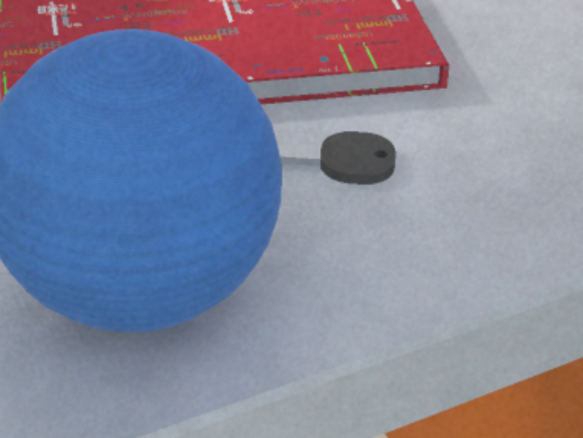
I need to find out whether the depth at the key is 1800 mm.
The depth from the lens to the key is 407 mm.
